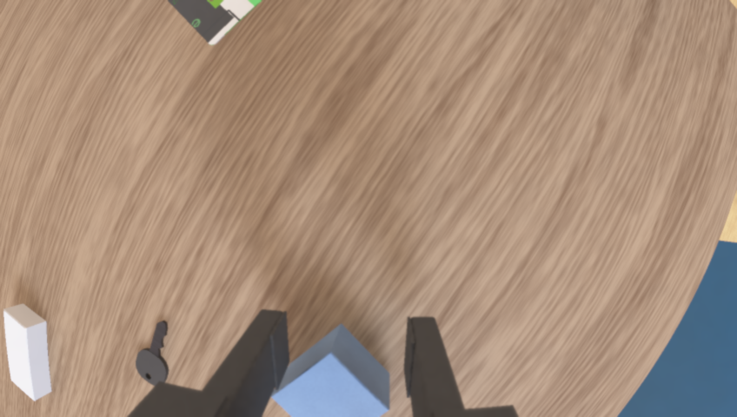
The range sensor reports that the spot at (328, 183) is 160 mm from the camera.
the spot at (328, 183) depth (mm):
160
